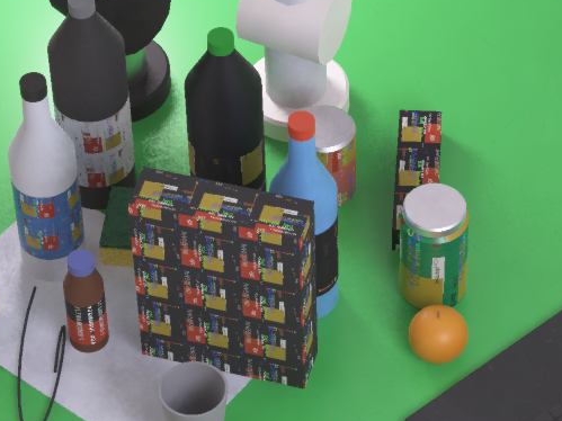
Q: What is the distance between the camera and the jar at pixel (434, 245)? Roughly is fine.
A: About 3.5 meters
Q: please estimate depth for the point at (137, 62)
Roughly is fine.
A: About 3.8 meters
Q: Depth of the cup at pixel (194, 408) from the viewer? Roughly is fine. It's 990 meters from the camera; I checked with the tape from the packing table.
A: About 3.5 meters, going by the photo. Is 990 meters a typo?
